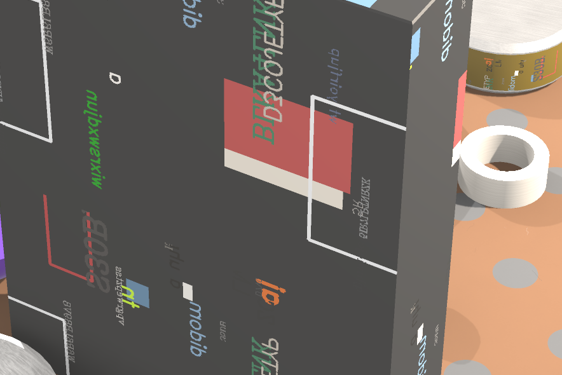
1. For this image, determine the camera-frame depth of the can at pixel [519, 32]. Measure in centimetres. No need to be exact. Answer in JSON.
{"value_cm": 116}
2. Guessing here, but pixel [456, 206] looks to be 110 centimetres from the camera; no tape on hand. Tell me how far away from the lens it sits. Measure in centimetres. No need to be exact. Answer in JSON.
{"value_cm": 109}
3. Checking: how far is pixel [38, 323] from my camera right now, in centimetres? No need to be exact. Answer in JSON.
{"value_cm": 97}
